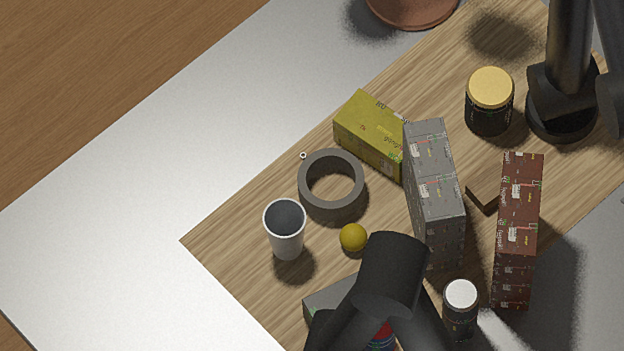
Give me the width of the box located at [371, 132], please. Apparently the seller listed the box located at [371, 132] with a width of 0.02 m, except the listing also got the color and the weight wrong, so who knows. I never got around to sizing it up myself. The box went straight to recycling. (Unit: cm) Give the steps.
Depth ≈ 354.0 cm
Opposite edges: (340, 110), (401, 150)
Span in pixels = √((401 − 340)² + (150 − 110)²) = 73 px
Focal length ≈ 2330 px
Real span = depth × span in pixels ÷ focal length = 354.0 × 73 ÷ 2330 = 11.1 cm
